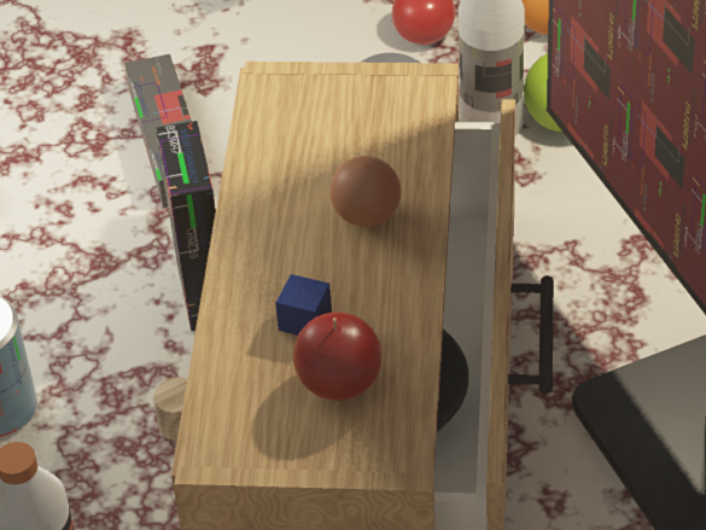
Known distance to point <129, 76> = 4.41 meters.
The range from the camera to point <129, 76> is 4.41 meters.
